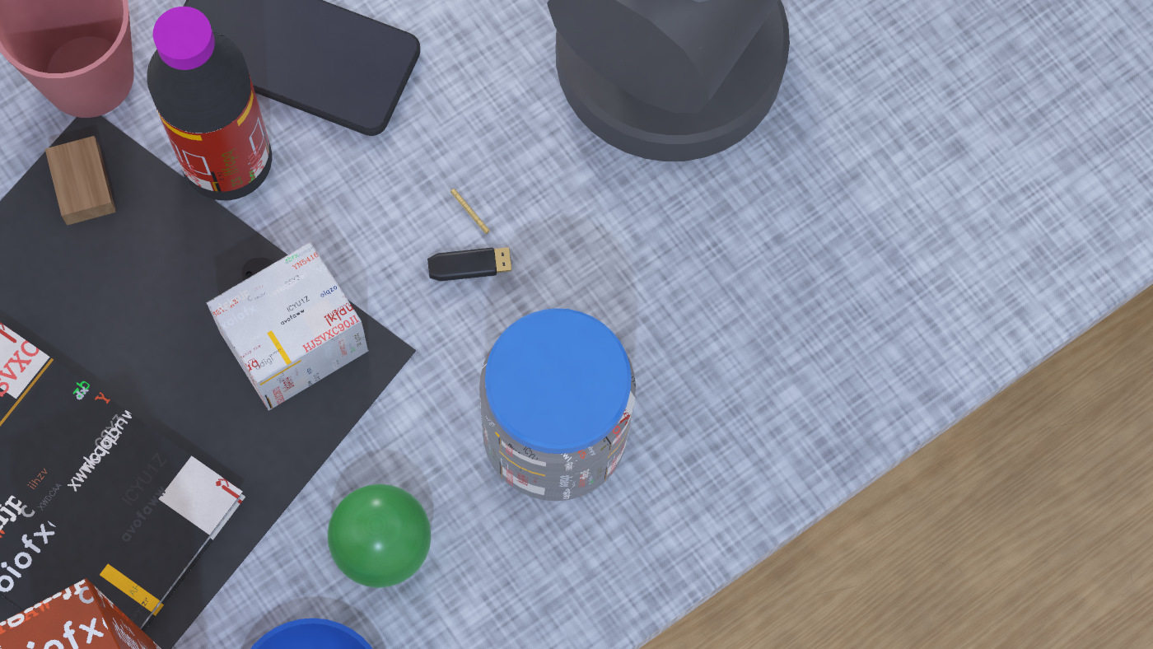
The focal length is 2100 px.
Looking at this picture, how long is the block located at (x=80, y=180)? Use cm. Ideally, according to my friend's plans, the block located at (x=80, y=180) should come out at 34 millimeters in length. 4.7 cm
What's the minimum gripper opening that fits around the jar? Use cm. 8.1 cm
